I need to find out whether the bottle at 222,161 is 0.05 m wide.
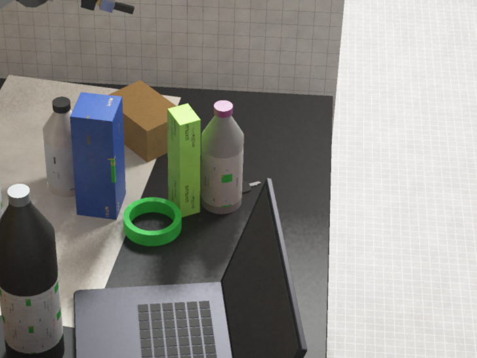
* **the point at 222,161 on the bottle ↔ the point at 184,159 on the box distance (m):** 0.06
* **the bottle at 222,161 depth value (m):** 2.16
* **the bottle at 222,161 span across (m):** 0.07
